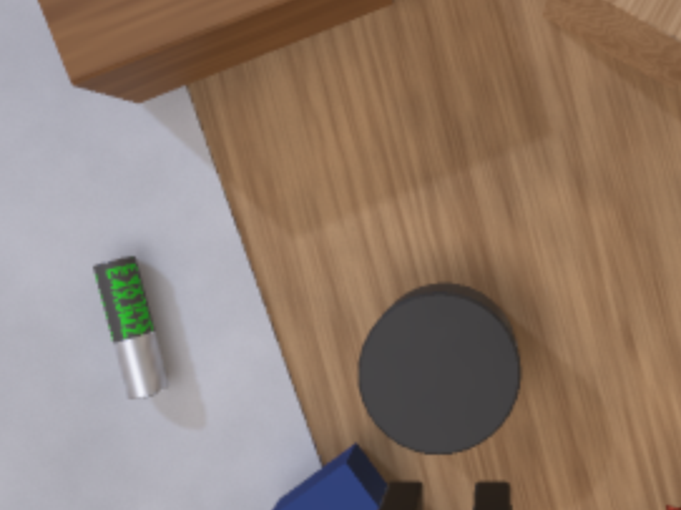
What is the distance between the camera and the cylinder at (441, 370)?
25.9 cm
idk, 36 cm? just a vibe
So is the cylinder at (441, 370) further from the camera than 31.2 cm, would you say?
no
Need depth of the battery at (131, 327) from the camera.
29.3 cm
